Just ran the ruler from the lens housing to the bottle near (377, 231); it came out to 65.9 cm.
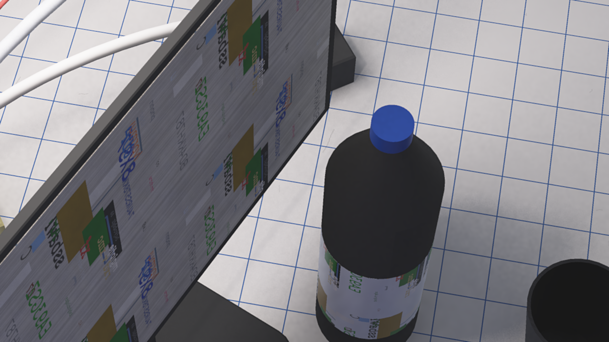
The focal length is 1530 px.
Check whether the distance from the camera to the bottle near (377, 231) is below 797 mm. yes
